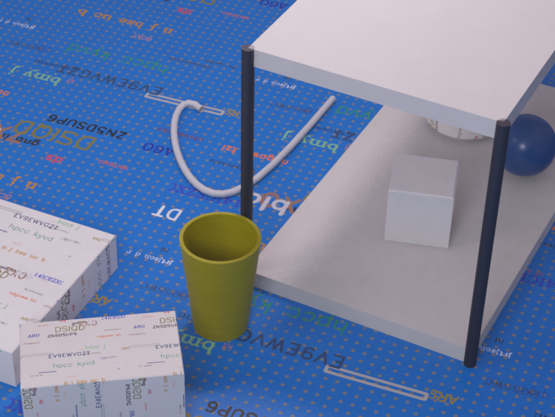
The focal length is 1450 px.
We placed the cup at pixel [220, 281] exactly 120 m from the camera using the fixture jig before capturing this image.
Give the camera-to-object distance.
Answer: Roughly 115.8 centimeters. The 120 m figure must have the wrong number or unit.
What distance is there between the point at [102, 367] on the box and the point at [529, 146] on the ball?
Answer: Roughly 47.7 centimeters.
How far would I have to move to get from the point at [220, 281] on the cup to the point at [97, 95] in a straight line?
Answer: Roughly 40.8 centimeters.
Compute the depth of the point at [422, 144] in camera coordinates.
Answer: Roughly 141.4 centimeters.
